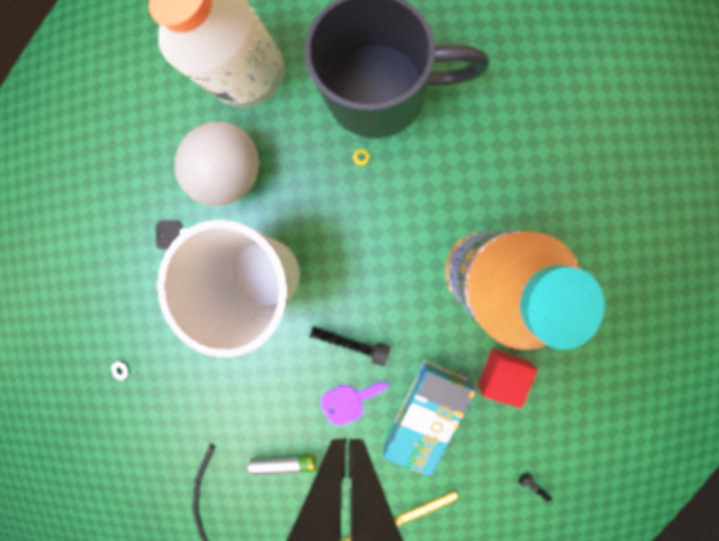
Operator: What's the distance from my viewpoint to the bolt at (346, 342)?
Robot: The camera is 344 mm from the bolt at (346, 342).
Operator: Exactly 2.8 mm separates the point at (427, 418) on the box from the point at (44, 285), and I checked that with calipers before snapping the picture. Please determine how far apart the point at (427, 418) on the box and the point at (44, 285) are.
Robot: Roughly 327 mm. The 2.8 mm figure must have the wrong number or unit.
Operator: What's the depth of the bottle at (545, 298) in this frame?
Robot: Approximately 171 mm.
